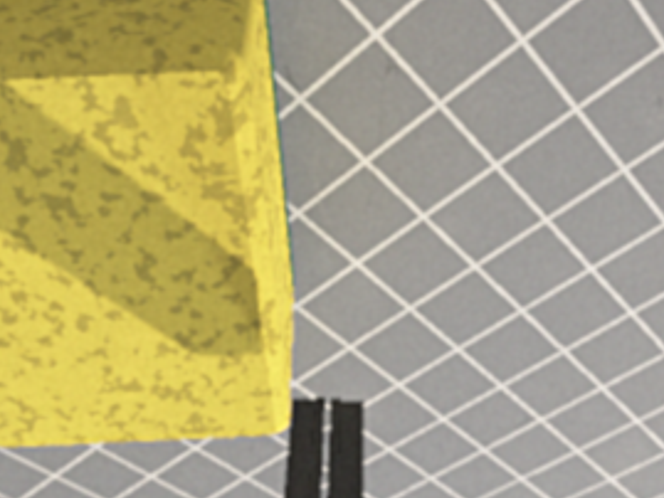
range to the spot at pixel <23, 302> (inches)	4.1
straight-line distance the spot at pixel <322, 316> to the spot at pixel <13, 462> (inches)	3.4
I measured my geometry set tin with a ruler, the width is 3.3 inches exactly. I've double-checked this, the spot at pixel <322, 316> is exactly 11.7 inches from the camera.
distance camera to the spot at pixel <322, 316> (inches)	11.7
